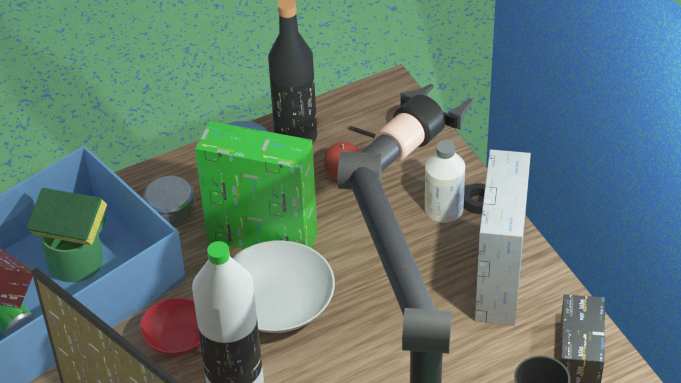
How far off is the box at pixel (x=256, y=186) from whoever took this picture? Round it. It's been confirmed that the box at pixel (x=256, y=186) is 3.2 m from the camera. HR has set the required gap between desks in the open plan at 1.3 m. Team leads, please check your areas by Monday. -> 3.2 m
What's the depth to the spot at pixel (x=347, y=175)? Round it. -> 2.8 m
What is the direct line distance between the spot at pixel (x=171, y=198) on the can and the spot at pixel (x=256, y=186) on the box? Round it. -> 0.3 m
